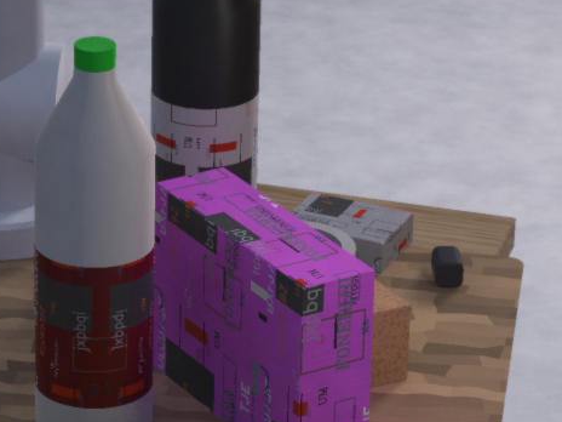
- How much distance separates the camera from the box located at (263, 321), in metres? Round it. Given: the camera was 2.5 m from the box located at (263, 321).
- 2.5 m
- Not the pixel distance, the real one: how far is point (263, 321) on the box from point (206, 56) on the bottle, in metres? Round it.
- 0.3 m
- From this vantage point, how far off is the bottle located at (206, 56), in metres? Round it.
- 2.7 m
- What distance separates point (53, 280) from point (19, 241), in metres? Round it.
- 0.4 m
